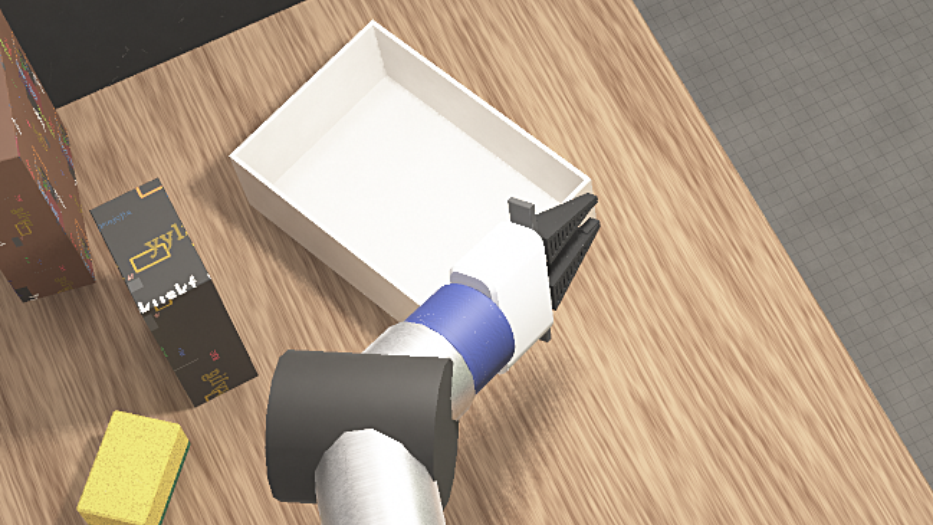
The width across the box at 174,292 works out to 0.06 m.
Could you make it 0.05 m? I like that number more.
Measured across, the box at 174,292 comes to 0.06 m.
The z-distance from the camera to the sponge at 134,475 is 1.69 m.
